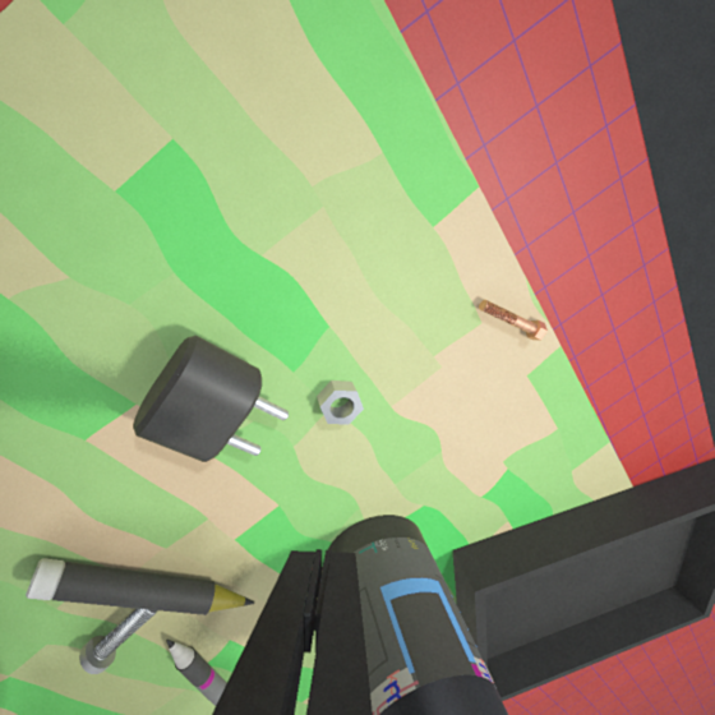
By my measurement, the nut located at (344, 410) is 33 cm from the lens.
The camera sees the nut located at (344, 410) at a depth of 33 cm.
